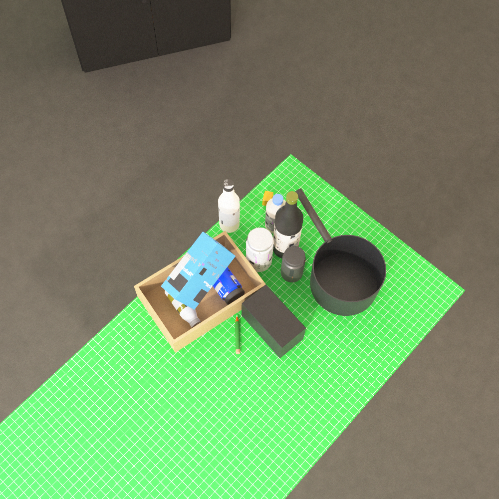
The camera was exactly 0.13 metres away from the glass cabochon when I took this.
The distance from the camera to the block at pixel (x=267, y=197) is 2.13 metres.
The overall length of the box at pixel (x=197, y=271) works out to 0.18 metres.
